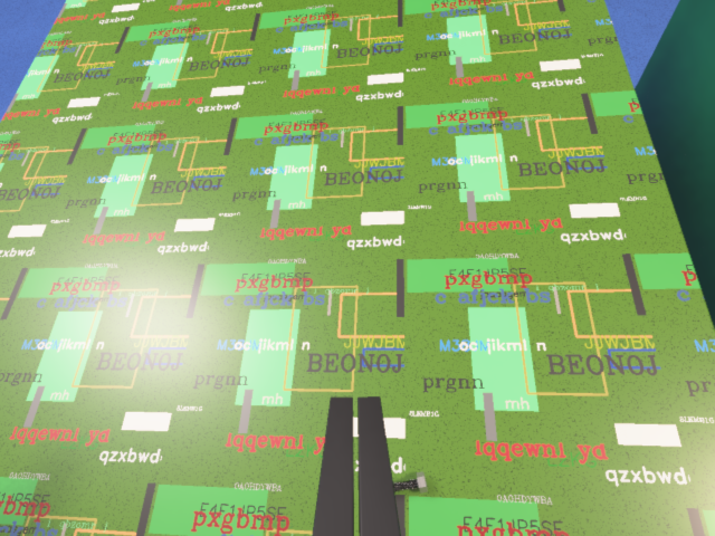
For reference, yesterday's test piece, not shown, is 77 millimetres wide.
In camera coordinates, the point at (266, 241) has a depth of 475 millimetres.
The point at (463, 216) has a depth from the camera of 458 millimetres.
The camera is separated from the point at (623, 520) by 324 millimetres.
